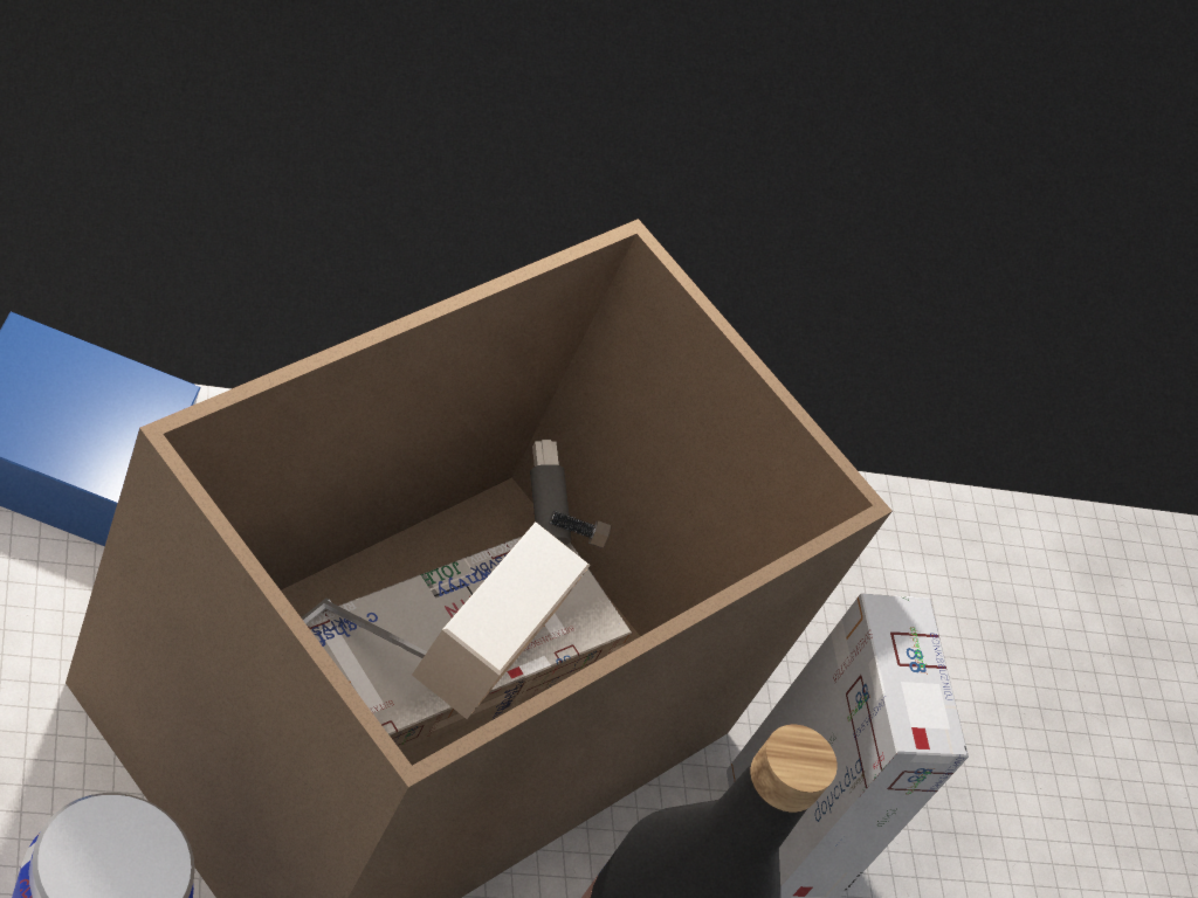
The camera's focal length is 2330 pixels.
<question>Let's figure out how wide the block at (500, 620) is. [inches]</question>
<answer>1.3</answer>
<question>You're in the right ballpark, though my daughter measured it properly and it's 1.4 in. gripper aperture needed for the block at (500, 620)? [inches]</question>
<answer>1.4</answer>
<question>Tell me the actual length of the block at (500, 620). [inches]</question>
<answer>3.8</answer>
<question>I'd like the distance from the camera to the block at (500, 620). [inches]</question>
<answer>44.3</answer>
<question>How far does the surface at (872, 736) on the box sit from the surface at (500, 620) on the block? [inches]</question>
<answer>7.7</answer>
